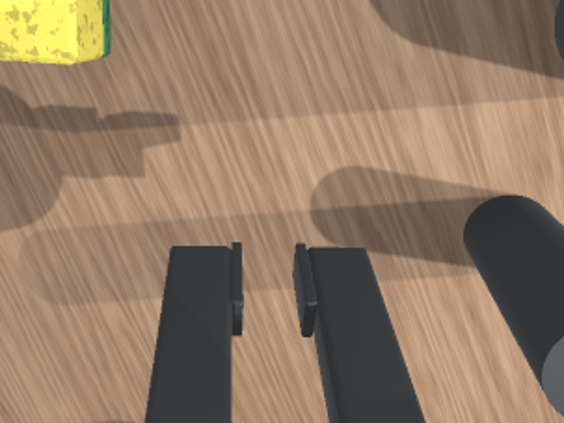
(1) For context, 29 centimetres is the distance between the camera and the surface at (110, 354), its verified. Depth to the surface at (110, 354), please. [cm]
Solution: 29 centimetres
